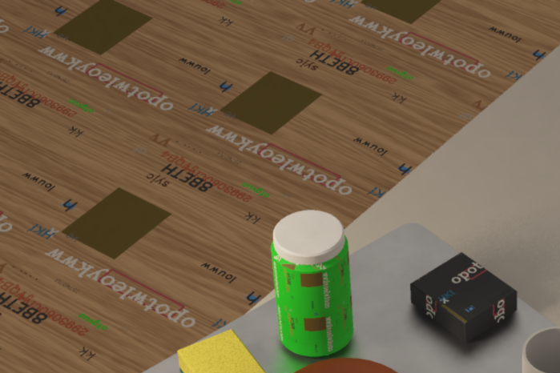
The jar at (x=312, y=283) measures 8 centimeters across.
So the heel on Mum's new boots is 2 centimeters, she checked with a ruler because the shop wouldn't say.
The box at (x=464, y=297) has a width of 10 centimeters.
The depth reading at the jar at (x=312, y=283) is 245 centimeters.
